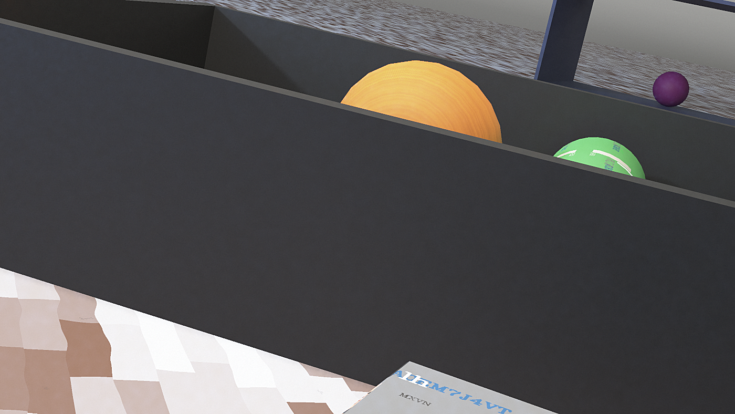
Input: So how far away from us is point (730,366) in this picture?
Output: 26 centimeters
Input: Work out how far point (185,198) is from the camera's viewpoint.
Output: 29.6 centimeters
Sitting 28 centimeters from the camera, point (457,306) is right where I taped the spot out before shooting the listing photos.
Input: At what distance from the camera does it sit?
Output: 28 centimeters
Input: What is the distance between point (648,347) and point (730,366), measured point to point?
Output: 2.1 centimeters
